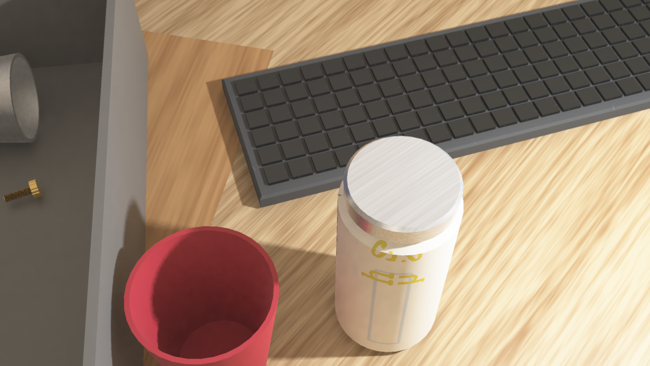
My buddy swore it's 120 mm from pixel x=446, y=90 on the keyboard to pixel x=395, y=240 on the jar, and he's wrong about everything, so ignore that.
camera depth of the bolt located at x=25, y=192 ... 567 mm
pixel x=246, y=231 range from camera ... 562 mm
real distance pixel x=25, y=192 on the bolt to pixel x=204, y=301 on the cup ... 178 mm
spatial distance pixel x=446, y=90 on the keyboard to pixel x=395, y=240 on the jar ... 261 mm
